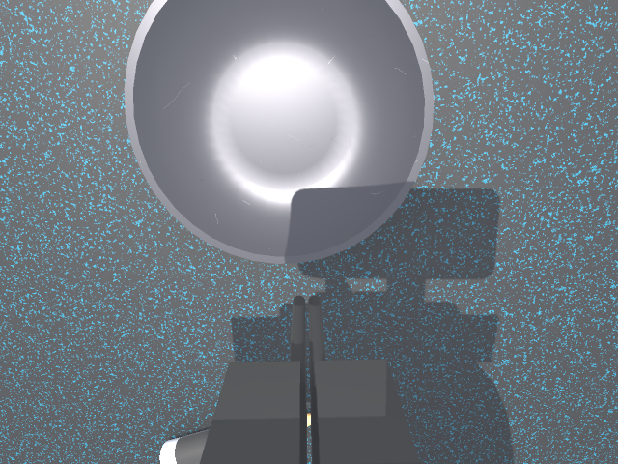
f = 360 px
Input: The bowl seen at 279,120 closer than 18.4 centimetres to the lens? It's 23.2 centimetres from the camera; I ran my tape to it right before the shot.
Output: no
